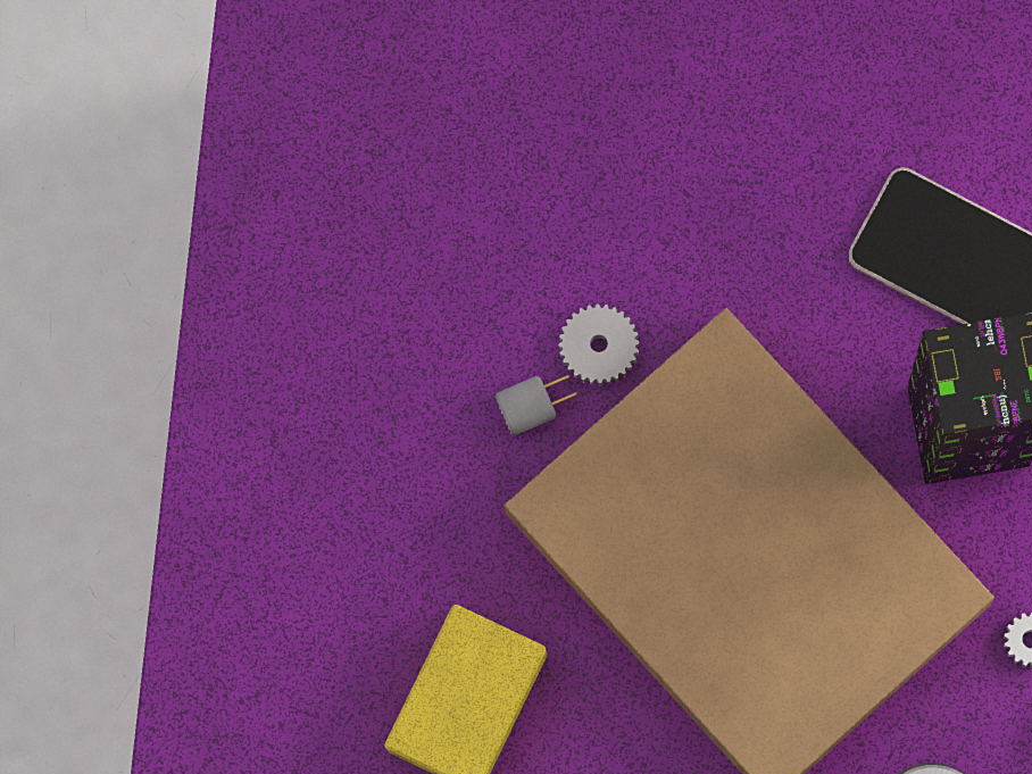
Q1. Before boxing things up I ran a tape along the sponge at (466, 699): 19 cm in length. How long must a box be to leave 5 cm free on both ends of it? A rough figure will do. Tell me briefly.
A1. That comes to 29 cm.

